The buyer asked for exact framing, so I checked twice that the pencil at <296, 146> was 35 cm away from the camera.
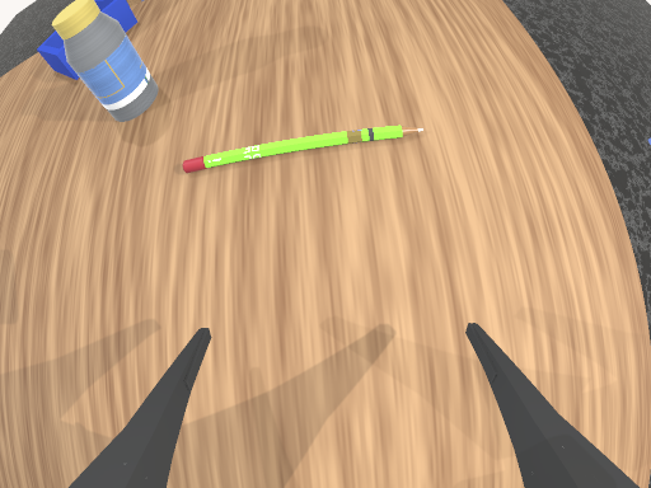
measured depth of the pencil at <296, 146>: 35 cm
